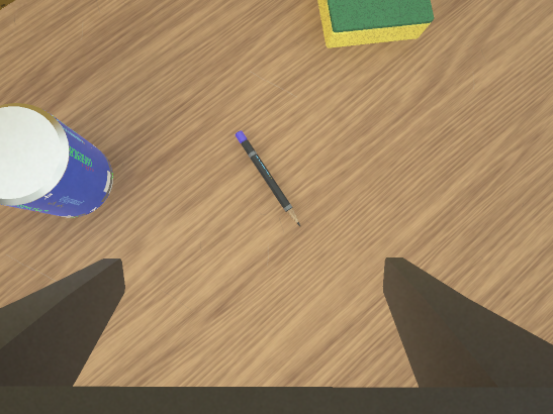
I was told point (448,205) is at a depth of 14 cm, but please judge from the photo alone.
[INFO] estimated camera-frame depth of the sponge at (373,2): 39 cm
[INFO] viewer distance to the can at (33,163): 28 cm
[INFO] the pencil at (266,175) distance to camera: 39 cm
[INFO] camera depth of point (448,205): 42 cm
